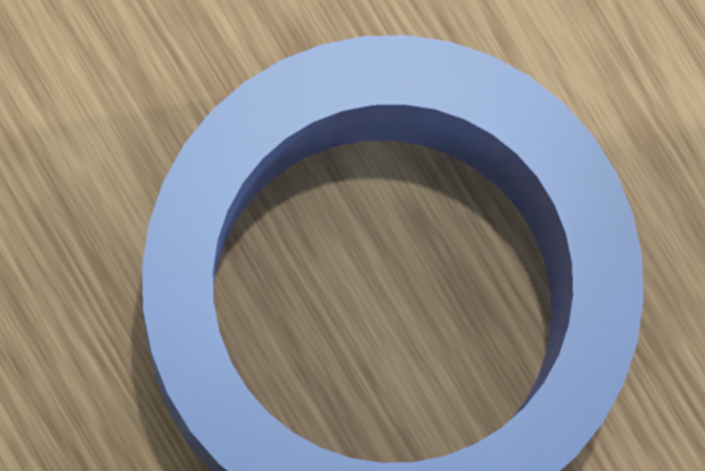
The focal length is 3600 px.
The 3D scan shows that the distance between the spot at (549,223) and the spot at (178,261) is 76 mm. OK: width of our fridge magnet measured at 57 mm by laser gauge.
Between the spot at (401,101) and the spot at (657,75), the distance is 73 mm.
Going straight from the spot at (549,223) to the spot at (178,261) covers 76 mm.
